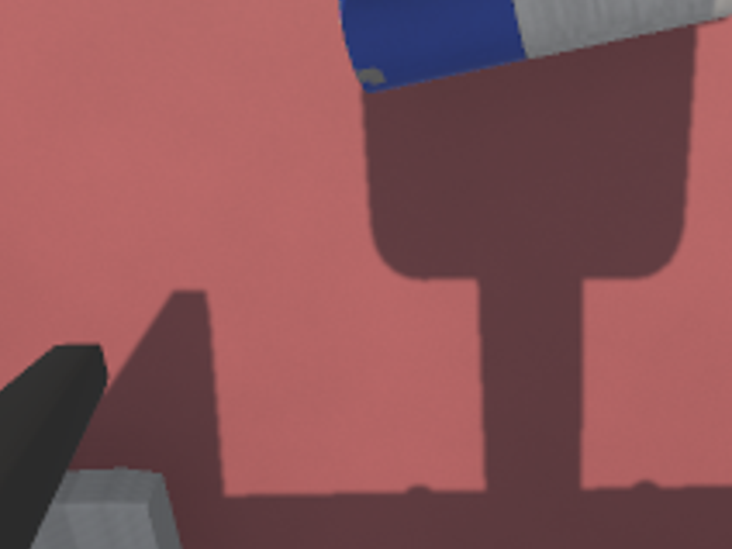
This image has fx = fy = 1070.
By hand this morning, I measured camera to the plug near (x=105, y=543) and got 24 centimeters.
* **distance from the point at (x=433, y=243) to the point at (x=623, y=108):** 5 centimeters
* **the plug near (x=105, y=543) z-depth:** 24 centimeters
